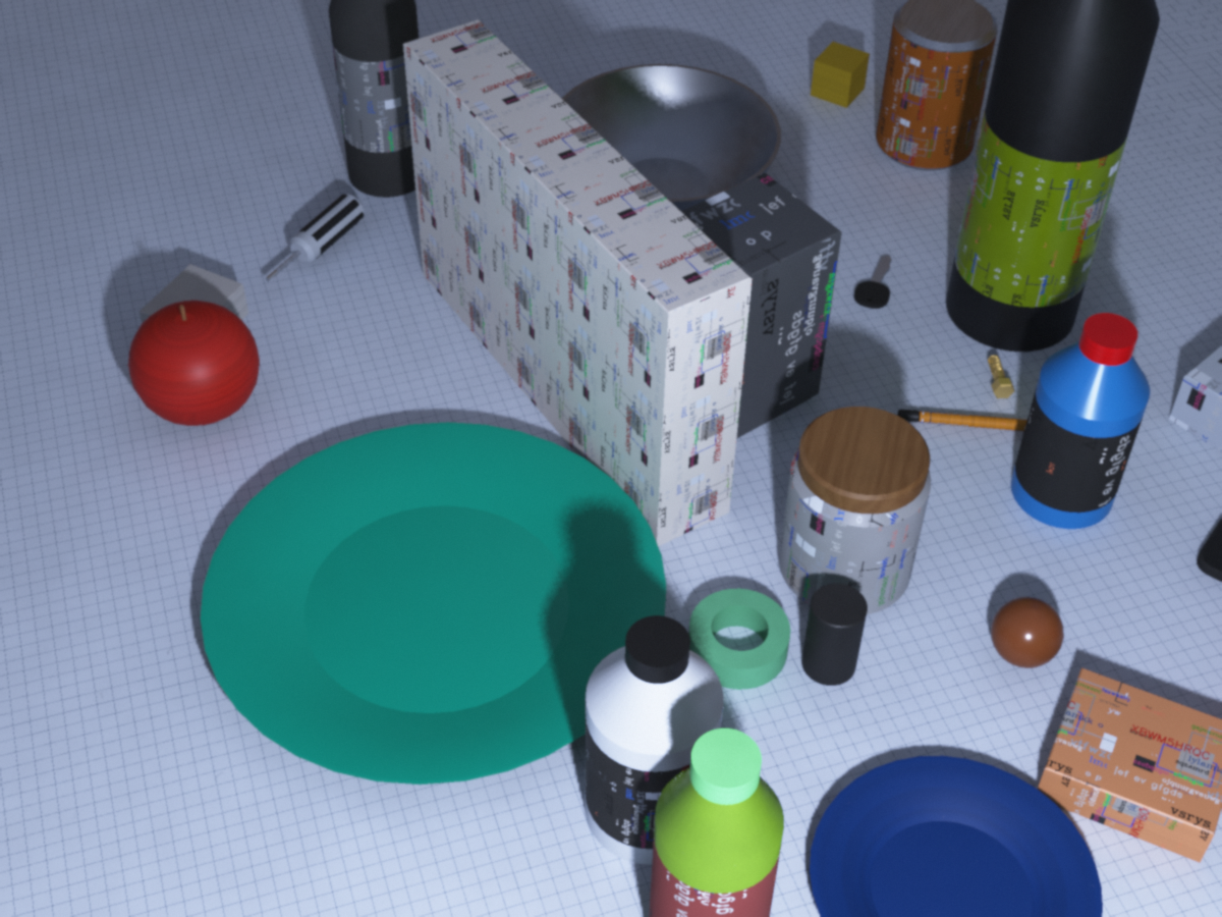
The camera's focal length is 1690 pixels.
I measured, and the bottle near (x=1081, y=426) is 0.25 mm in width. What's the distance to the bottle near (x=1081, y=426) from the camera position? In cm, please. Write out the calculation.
0.25 mm can't be right, so I'll go by the picture.
Real size ≈ 6.1 cm
Opposite edges: (1032, 403), (1135, 437)
Size in pixels = sqrt((1135 - 1032)^2 + (437 - 403)^2) = 108 px
Depth = focal length * real size / size in pixels = 1690 * 6.1 / 108 = 95.5 cm
